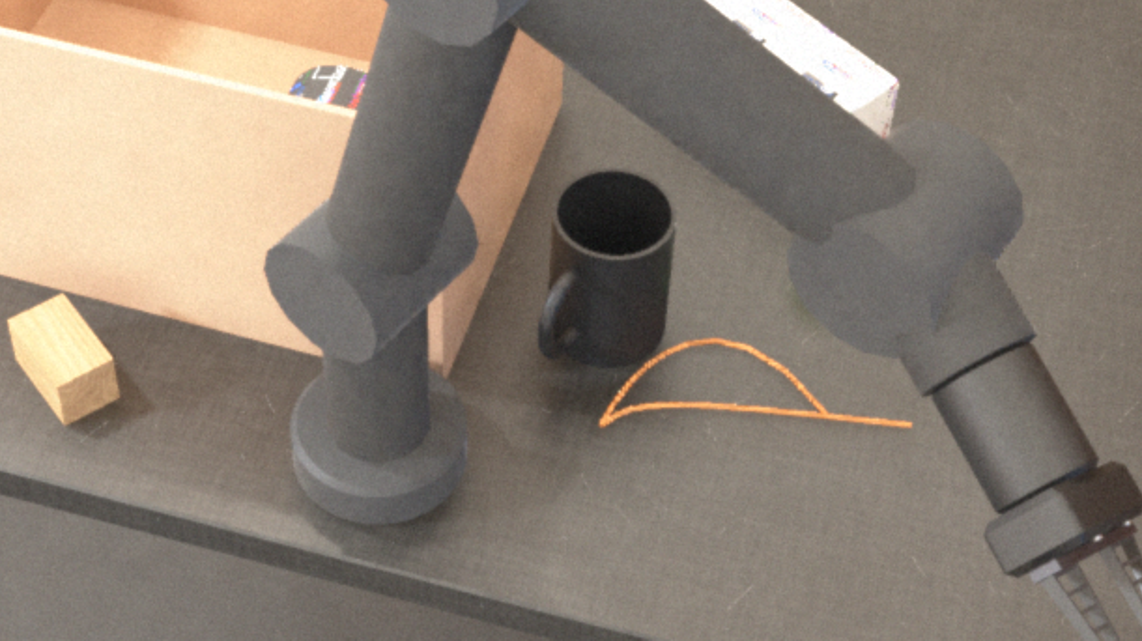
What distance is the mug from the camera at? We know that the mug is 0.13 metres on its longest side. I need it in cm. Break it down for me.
Actual size ≈ 13.0 cm, as given
Endpoints: (596, 365), (620, 168)
Size in the image = √((620 − 596)² + (365 − 168)²) = 198 px
Focal length ≈ 2260 px
Distance = focal length × actual size / size in the image = 2260 × 13.0 / 198 = 148.4 cm
